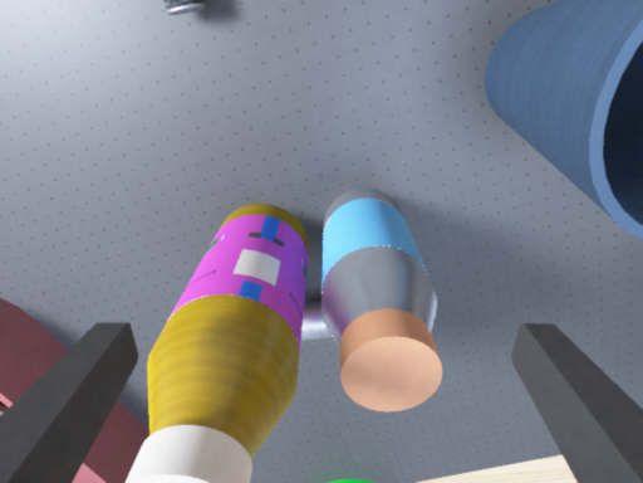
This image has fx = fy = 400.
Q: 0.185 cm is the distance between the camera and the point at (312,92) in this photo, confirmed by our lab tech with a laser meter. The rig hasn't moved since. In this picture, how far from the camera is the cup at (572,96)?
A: 0.1 m.
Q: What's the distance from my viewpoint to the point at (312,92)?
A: About 0.185 m, going by the photo. Is 0.185 cm a typo?
